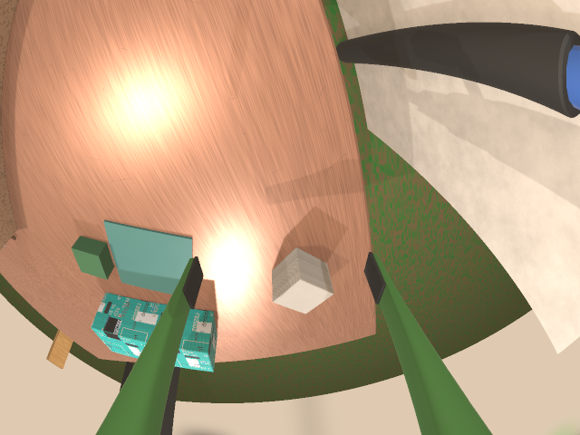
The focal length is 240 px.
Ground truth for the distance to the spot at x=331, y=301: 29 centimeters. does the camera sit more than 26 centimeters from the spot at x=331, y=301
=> Yes.
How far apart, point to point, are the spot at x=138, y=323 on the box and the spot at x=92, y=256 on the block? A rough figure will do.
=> Approximately 10 centimeters.
